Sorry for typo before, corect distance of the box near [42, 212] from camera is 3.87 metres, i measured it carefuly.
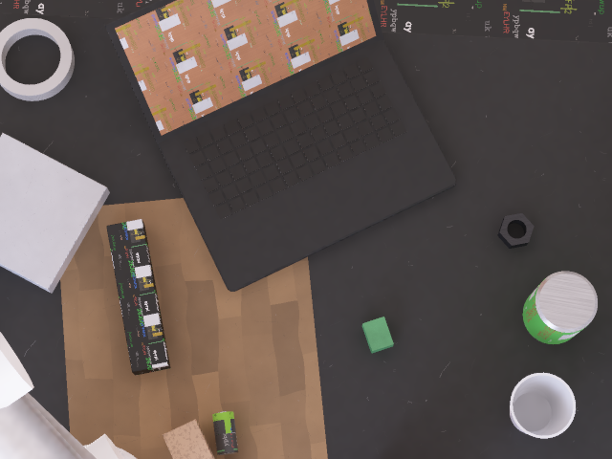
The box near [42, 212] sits 3.87 metres from the camera.
